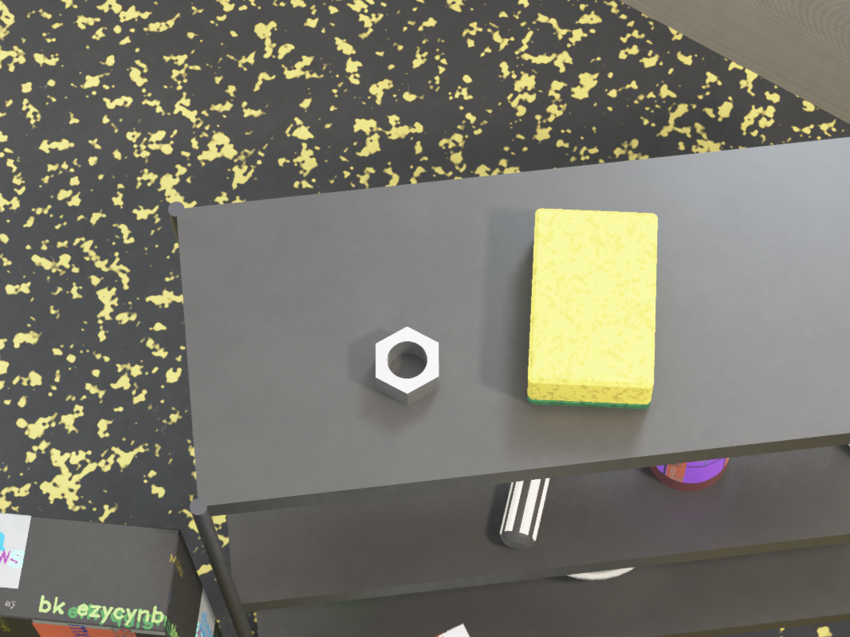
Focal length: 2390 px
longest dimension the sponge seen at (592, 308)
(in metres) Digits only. 0.1
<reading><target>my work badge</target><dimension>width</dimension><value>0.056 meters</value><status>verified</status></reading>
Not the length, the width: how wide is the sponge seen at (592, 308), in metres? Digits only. 0.06
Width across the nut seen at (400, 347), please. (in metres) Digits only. 0.03
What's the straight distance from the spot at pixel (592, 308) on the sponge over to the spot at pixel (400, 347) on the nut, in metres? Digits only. 0.1
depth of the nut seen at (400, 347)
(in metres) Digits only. 1.23
